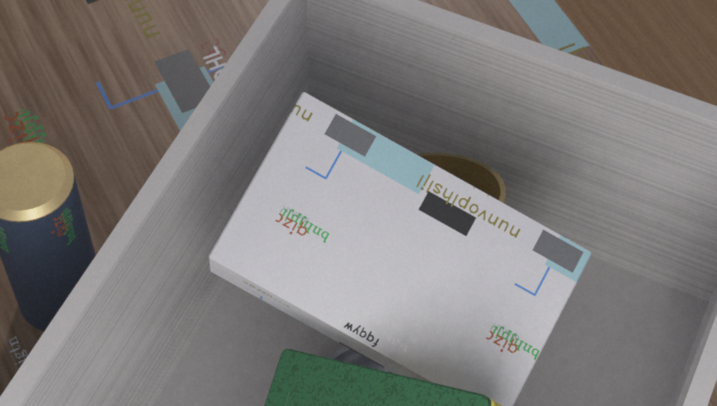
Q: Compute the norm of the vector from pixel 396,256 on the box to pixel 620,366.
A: 230 mm.
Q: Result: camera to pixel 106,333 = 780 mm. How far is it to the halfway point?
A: 390 mm.
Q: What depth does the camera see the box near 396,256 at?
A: 745 mm.
